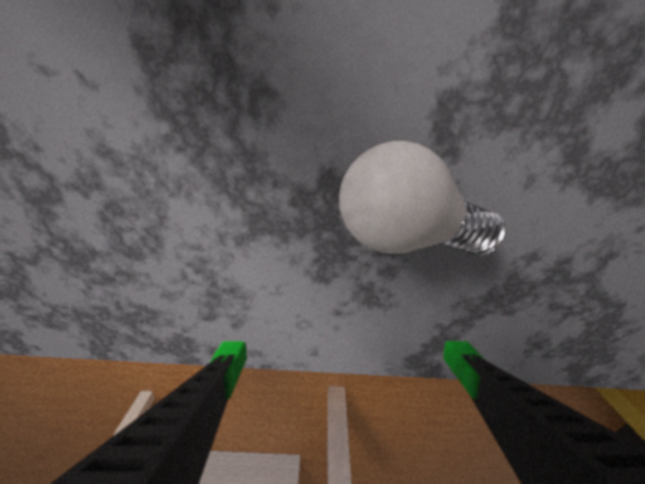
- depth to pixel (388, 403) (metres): 1.531
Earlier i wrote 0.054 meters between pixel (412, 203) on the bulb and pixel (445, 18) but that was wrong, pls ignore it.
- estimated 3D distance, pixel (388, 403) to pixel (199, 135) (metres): 1.816
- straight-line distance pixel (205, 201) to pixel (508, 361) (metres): 0.304
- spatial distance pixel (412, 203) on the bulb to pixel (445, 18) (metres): 0.093
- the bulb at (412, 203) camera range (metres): 0.103
